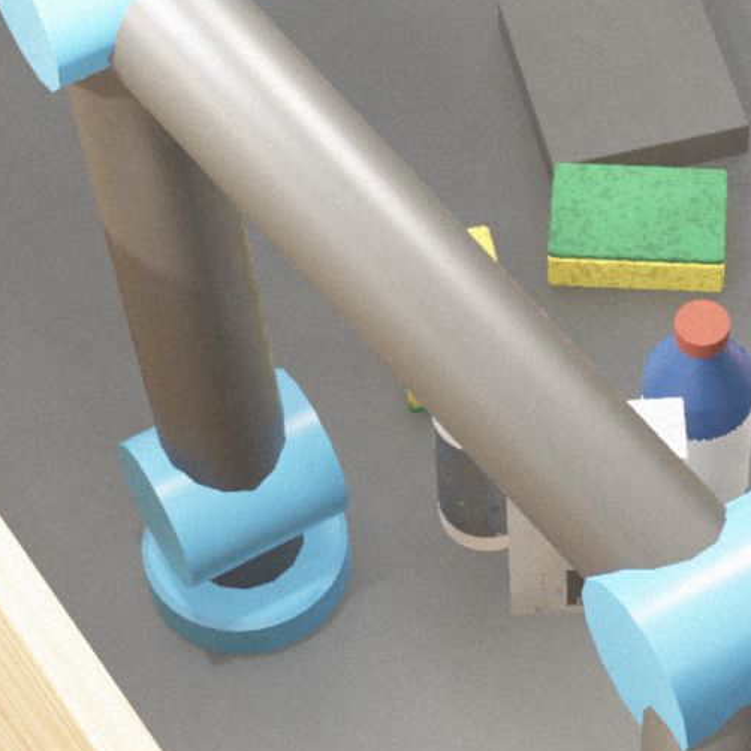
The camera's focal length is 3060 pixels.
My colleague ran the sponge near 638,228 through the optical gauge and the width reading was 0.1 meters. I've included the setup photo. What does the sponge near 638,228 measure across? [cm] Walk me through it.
Actual size ≈ 10.0 cm (your figure)
So the width is 10.0 cm.
